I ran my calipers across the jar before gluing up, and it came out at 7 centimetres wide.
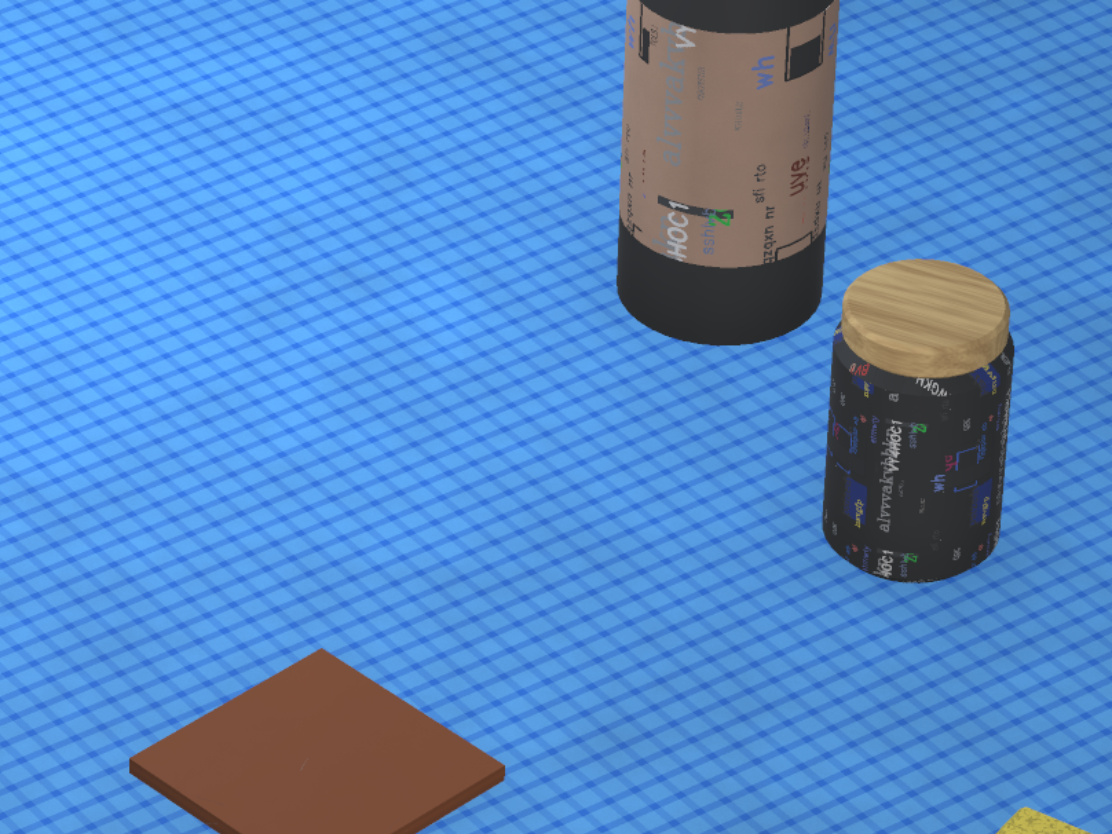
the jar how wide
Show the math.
Actual span ≈ 7.0 cm, as given
Answer: 7.0 cm
